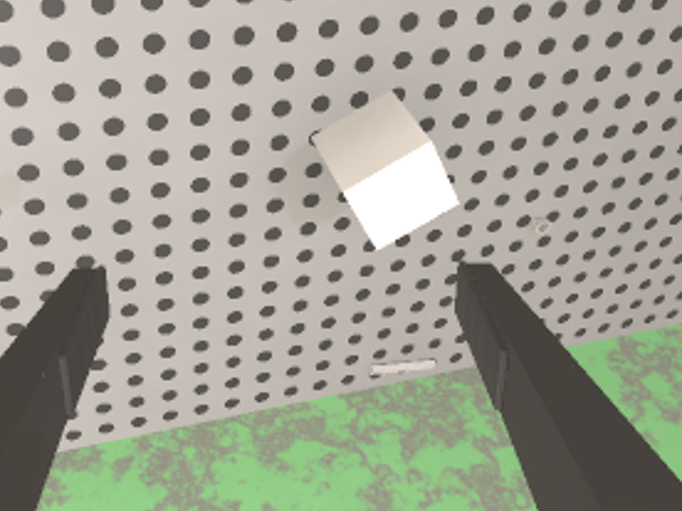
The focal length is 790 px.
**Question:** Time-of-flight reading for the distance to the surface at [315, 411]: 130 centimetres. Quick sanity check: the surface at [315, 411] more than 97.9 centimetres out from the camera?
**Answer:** Yes

